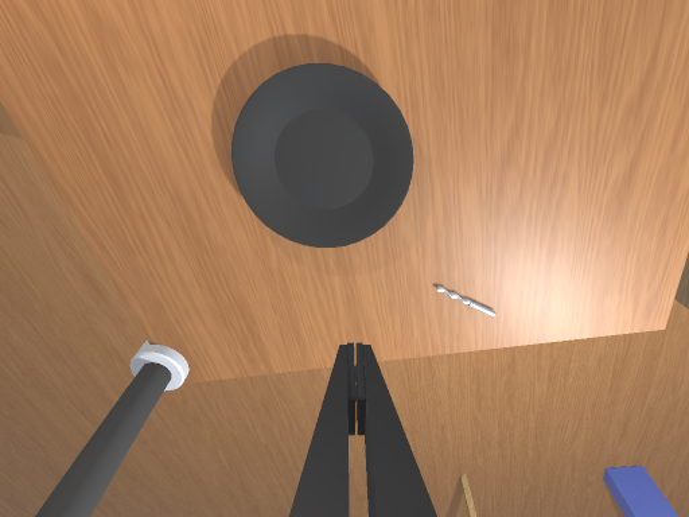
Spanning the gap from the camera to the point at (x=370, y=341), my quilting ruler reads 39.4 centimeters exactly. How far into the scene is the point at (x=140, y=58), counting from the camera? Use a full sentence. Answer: Relative to the camera, the point at (x=140, y=58) sits at a depth of 26.7 centimeters.
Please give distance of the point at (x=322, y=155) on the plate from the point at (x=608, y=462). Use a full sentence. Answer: The Euclidean distance from the point at (x=322, y=155) on the plate to the point at (x=608, y=462) measures 193.5 centimeters.
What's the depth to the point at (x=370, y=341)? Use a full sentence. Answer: Along the camera's viewing axis, the point at (x=370, y=341) is 39.4 centimeters out.
